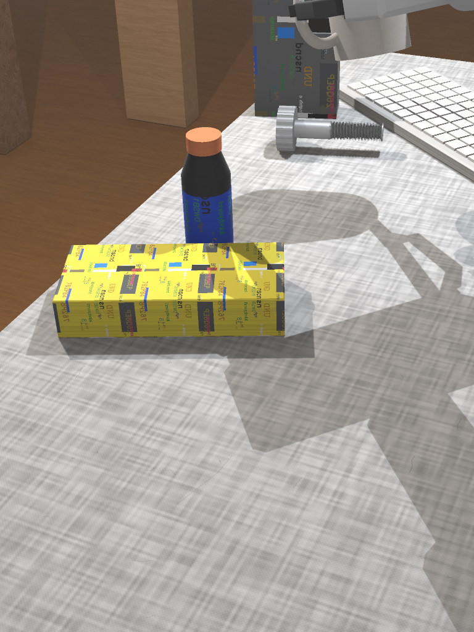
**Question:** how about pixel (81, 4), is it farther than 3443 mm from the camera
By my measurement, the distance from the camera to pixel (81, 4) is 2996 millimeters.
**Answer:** no

